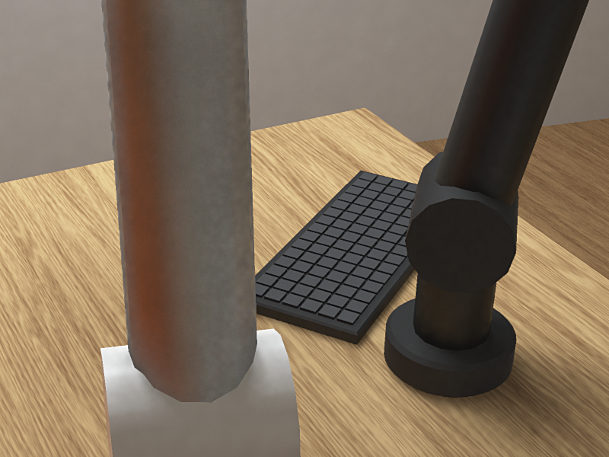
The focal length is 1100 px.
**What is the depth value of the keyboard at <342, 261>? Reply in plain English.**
Somewhere near 111 centimetres.

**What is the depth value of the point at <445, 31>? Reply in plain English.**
Depth: 304 centimetres.

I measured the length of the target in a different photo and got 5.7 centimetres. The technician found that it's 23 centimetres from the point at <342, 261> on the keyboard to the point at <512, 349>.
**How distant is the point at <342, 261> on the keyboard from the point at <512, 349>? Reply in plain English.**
It comes to 23 centimetres.

